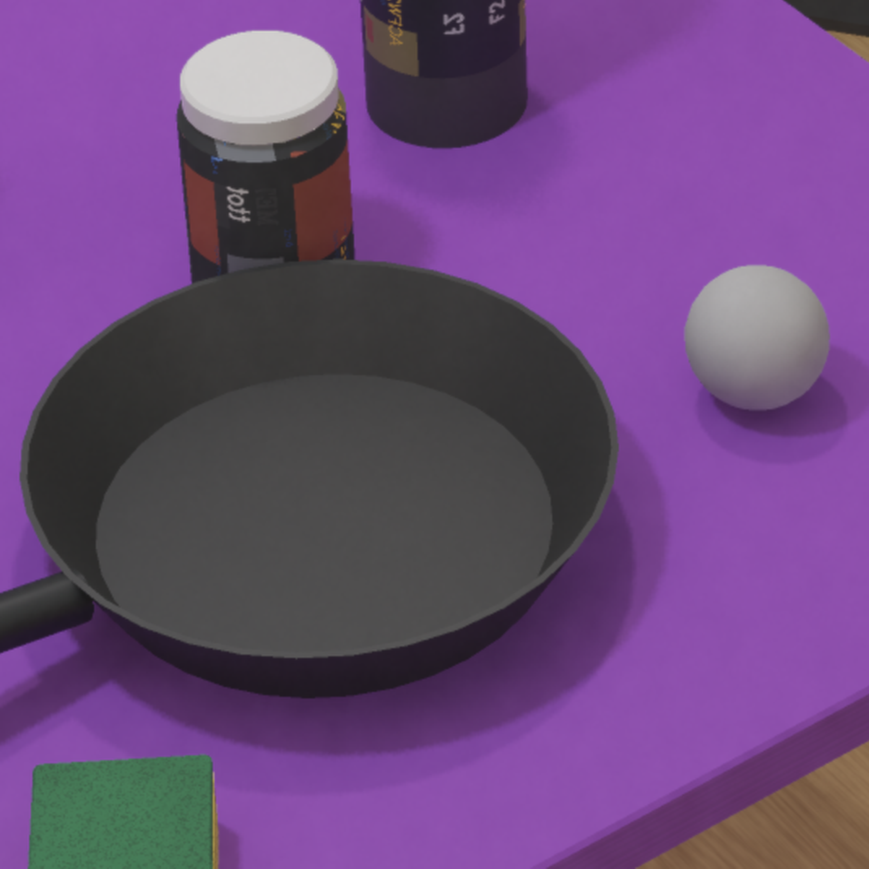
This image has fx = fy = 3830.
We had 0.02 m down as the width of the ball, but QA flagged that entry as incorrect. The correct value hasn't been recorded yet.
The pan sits 1.57 m from the camera.
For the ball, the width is 0.06 m.
